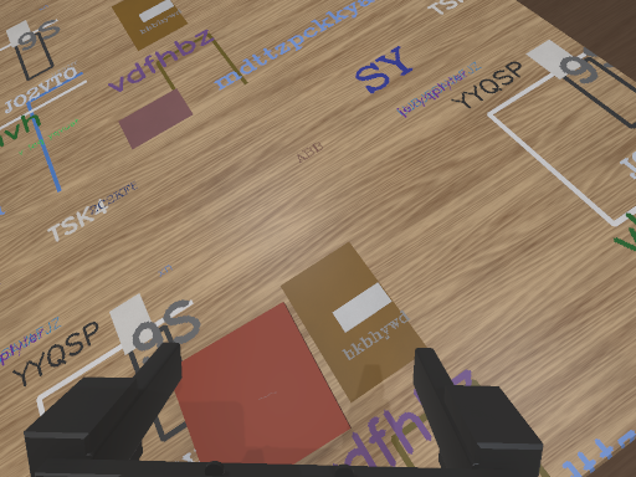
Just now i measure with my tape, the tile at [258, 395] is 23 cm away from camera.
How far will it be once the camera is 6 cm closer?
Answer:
17 cm
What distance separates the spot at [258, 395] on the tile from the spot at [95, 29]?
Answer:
41 cm
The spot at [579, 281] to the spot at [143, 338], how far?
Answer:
28.4 cm
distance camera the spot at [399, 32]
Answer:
33.9 cm
